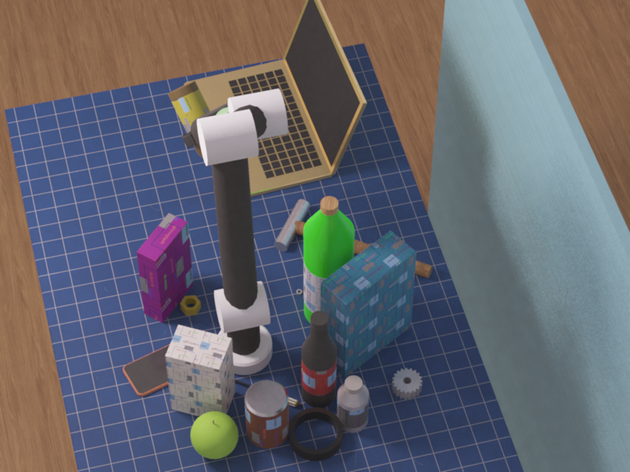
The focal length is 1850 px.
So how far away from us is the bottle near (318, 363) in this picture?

About 3.12 metres

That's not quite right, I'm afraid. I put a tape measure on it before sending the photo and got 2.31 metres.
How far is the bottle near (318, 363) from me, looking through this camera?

2.31 metres

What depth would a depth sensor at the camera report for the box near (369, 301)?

About 2.33 metres

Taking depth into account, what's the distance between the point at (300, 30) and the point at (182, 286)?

About 0.45 metres

